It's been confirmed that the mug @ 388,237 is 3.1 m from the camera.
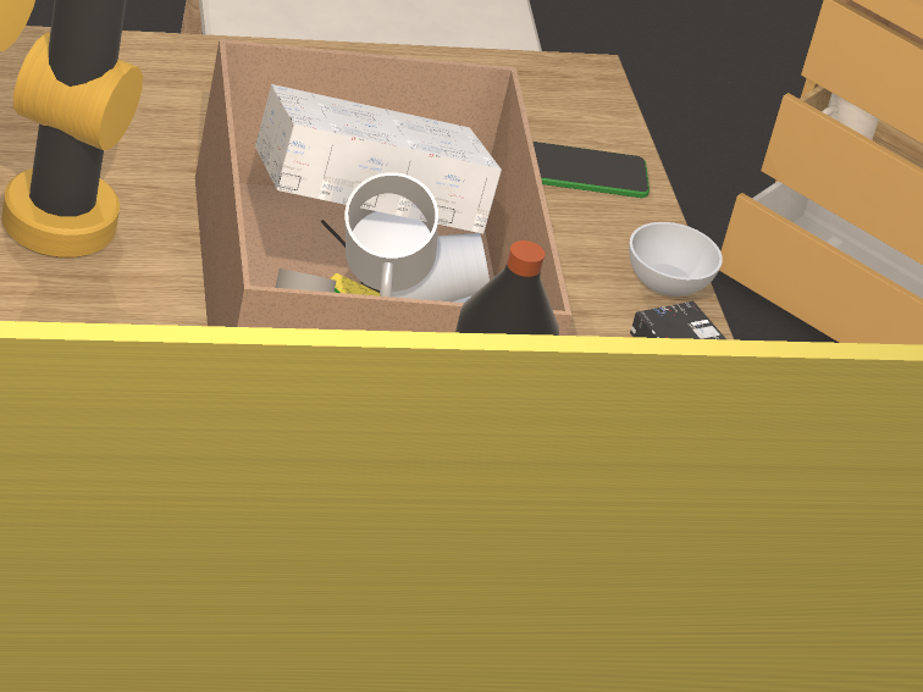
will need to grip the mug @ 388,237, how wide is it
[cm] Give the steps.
Distance: about 310.0 cm, as given
Opposite edges: (346, 234), (436, 234)
Size in the image = 436 - 346 = 90 px
Focal length: about 3300 px
Physical size = distance * size in the image / focal length = 310.0 * 90 / 3300 = 8.5 cm
